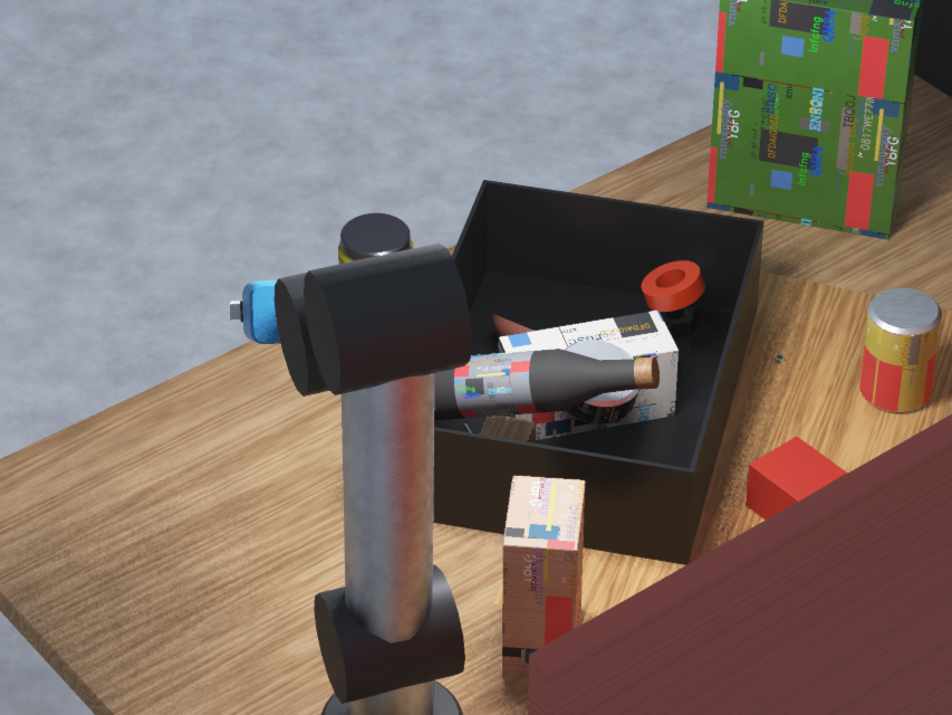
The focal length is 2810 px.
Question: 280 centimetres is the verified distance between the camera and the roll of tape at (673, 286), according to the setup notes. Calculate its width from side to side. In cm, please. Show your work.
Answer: Depth = 280.0 cm, as given
Edge pixels: (644, 295), (701, 276)
Size in the image = √((701 - 644)² + (295 - 276)²) = 60 px
Actual size = depth × size in the image / focal length = 280.0 × 60 / 2810 = 6.0 cm
